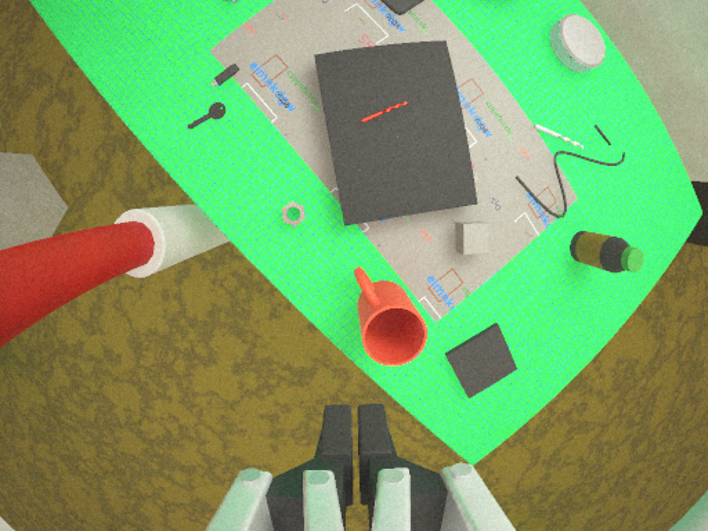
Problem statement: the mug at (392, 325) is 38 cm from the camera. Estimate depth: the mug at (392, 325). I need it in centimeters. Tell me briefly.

Based on your figure, 38 cm.

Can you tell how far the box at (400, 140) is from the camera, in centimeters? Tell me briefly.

It's 32 cm away.

